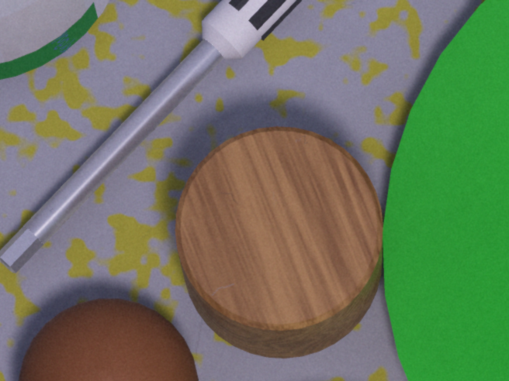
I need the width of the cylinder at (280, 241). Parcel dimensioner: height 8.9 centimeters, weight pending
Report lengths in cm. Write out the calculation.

Distance ≈ 104.2 cm
Edge pixels: (176, 242), (382, 242)
Span in pixels = 382 - 176 = 206 px
Focal length ≈ 4460 px
Actual span = distance · span in pixels / focal length = 104.2 · 206 / 4460 = 4.8 cm
